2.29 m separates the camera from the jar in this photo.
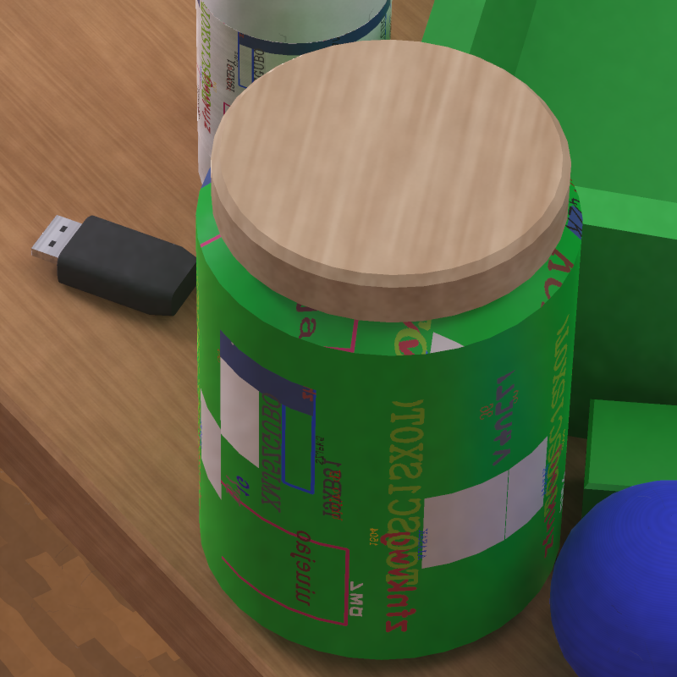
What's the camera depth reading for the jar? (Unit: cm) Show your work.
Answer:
Distance from the camera = 229.0 cm (as stated)
There's nothing to calculate: the depth is 229.0 cm.
